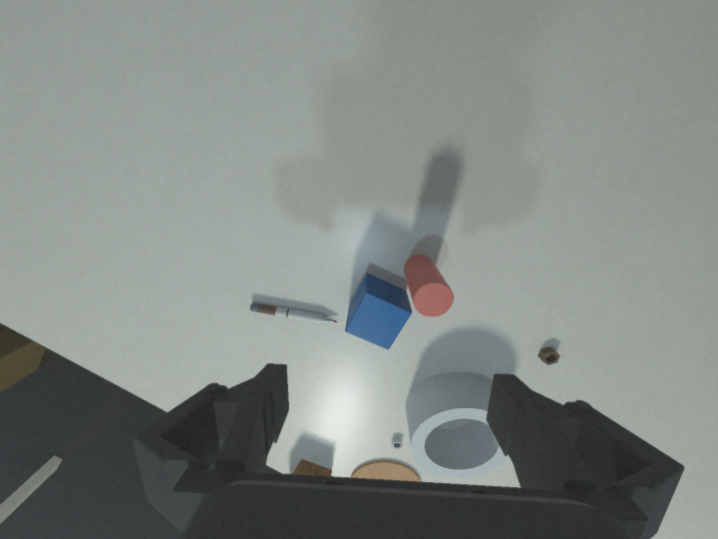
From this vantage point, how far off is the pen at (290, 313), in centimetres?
27.6
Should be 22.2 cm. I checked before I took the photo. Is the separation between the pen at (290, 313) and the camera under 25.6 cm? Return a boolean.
true
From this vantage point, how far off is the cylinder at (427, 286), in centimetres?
15.8
